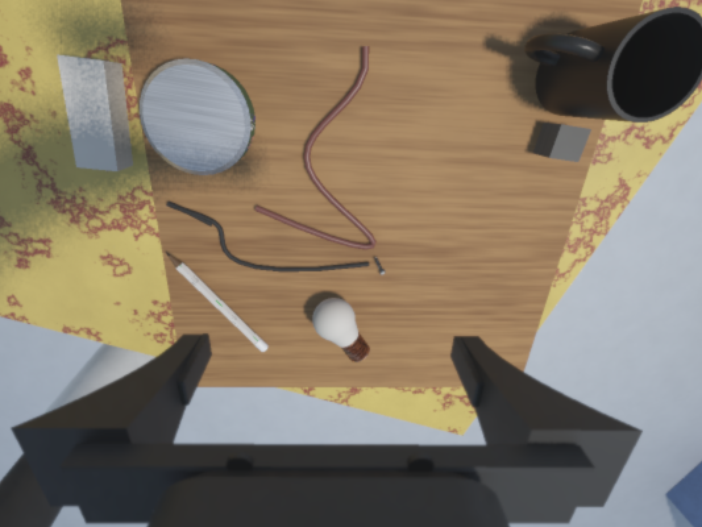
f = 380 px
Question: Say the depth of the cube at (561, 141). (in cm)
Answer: 32.9 centimetres.

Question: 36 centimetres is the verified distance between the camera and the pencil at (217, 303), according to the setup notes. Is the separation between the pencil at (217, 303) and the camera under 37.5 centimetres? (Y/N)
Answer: Y.

